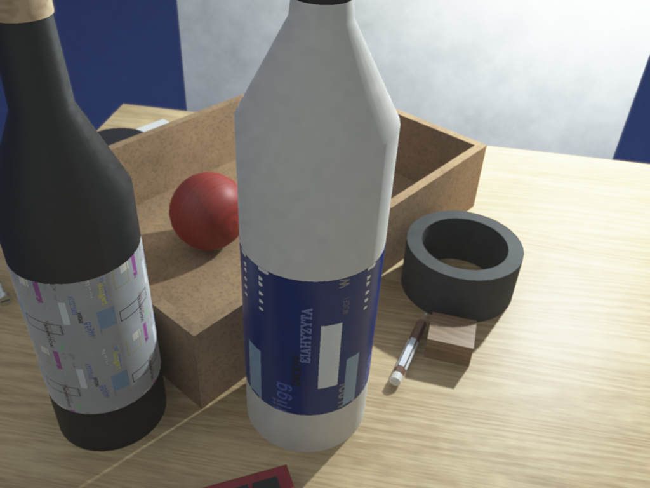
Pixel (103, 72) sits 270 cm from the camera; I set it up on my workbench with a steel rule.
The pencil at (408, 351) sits 51 cm from the camera.
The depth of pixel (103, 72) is 270 cm.
